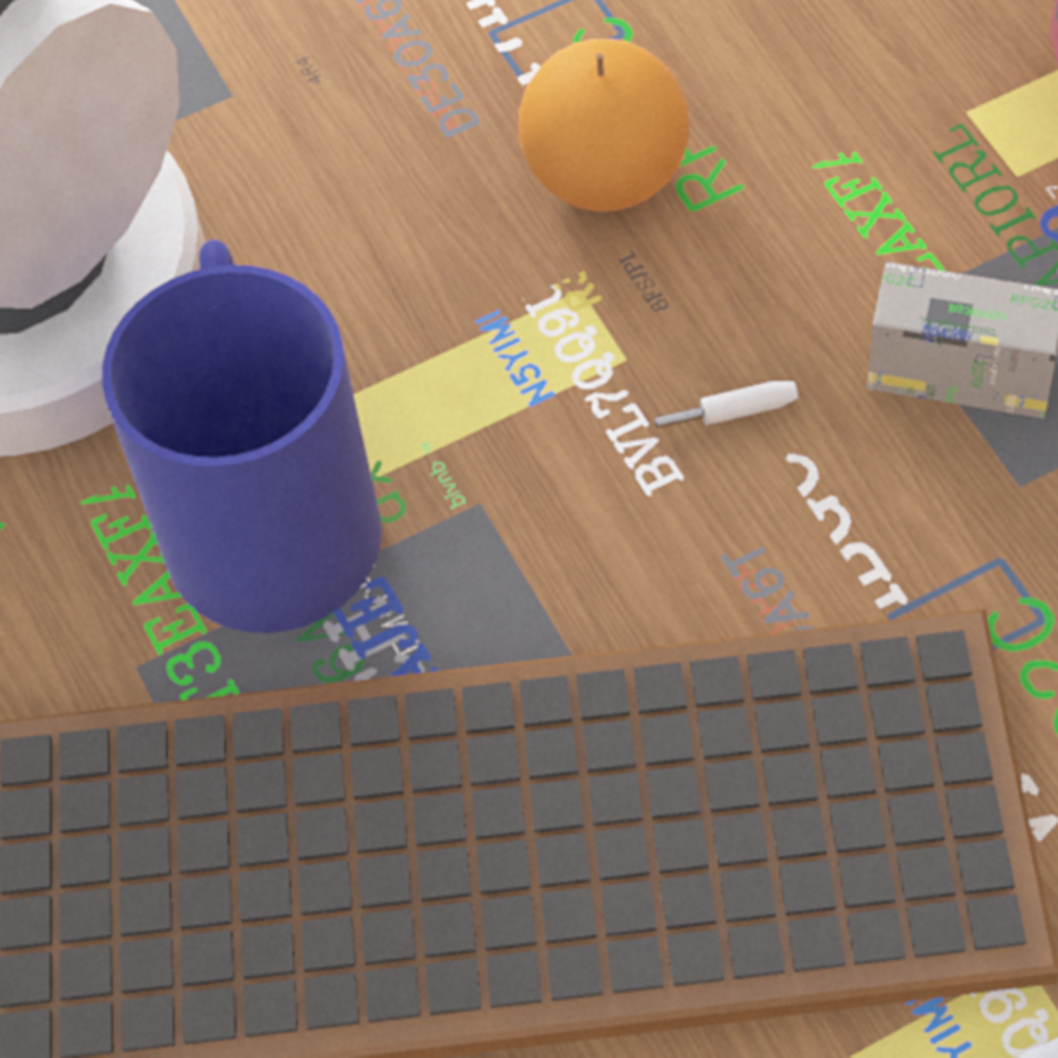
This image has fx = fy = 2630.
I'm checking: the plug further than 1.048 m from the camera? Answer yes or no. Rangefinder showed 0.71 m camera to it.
No

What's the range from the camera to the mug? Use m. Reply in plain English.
That's 0.687 m.

